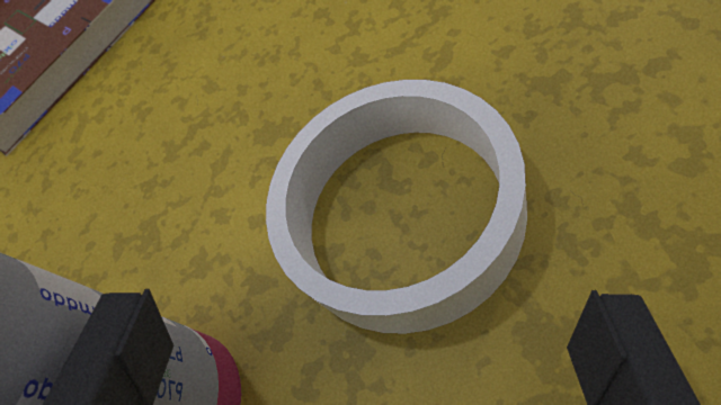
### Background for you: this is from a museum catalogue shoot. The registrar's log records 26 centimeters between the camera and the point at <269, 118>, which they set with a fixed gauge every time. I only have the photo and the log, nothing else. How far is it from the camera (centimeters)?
26

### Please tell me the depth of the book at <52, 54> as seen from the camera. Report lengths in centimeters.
32.1

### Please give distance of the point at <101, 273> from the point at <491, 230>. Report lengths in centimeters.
19.5

